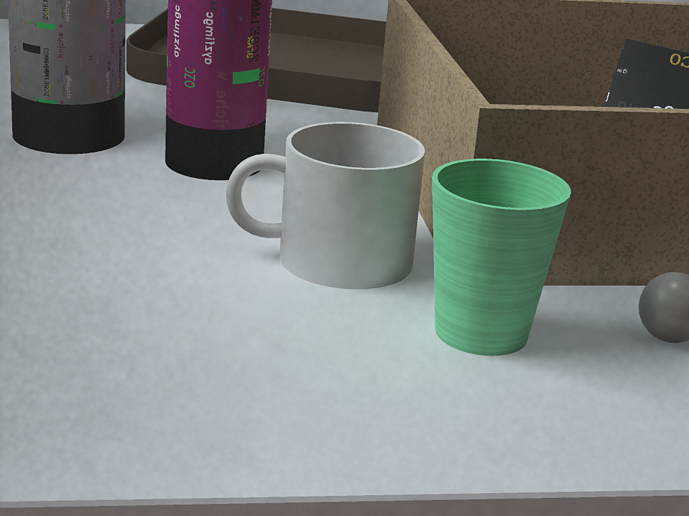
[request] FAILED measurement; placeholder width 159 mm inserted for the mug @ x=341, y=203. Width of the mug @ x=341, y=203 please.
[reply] 123 mm
